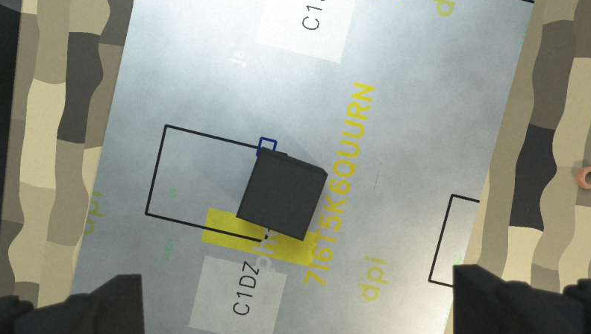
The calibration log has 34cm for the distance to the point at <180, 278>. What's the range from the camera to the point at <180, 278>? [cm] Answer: 34cm from the camera.
